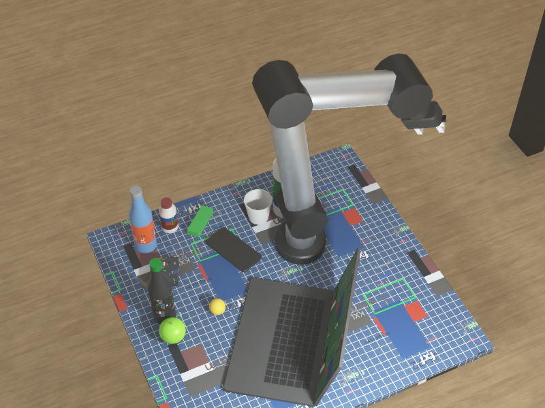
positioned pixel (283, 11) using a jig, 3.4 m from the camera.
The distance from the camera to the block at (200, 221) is 1.92 m.
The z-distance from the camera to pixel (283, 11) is 3.4 m.
